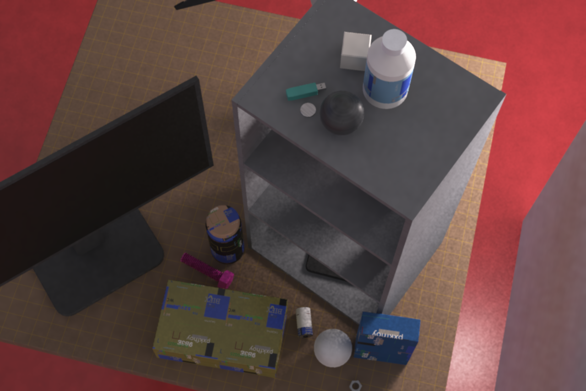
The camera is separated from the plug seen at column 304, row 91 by 1274 millimetres.
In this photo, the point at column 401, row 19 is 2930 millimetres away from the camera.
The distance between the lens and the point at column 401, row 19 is 2930 millimetres.
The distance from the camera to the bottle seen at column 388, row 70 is 1194 millimetres.
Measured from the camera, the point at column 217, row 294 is 1714 millimetres away.
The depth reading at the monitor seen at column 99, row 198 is 1625 millimetres.
